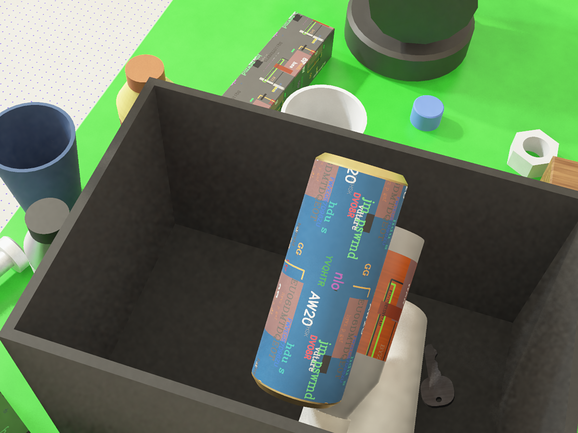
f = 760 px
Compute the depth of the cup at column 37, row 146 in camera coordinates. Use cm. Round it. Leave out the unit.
63
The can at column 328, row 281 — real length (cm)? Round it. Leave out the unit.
13
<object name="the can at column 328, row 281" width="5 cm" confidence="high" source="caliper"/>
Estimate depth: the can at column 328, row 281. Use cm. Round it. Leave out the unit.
39
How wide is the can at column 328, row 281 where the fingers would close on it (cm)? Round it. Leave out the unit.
5
